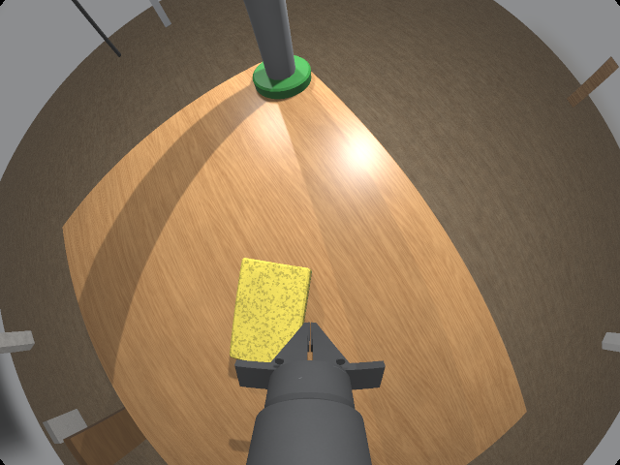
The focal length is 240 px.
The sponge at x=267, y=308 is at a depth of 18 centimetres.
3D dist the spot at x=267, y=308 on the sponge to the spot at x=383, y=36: 162 centimetres
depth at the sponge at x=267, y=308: 18 centimetres
